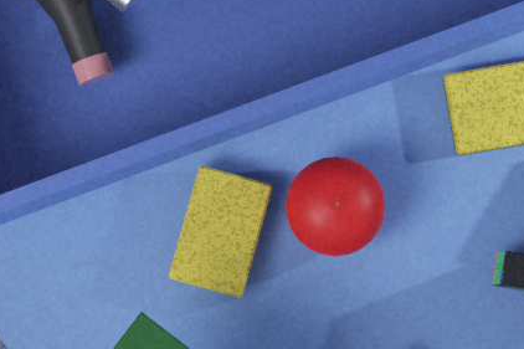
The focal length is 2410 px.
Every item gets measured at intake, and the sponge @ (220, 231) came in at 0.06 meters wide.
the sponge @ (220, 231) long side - 0.09 meters.
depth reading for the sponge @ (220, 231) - 1.88 meters.
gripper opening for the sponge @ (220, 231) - 0.06 meters.
